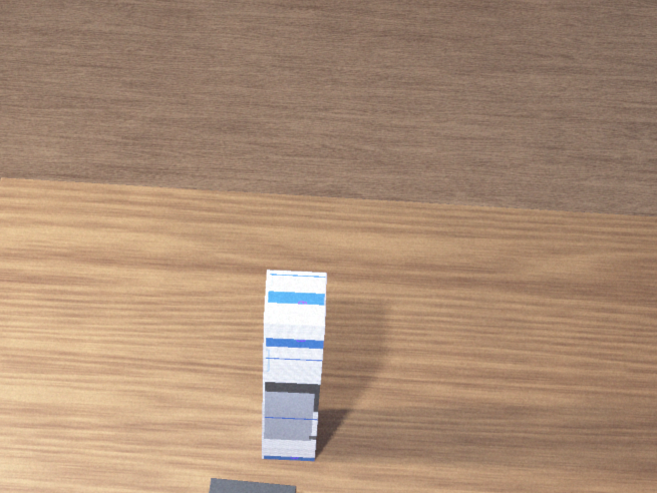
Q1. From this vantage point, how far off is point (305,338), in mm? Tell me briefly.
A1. I'd say 965 mm.

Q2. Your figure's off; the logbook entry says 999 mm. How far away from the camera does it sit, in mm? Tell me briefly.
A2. It's 999 mm away.

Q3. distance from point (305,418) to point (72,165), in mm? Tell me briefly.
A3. Straight line: 1486 mm.

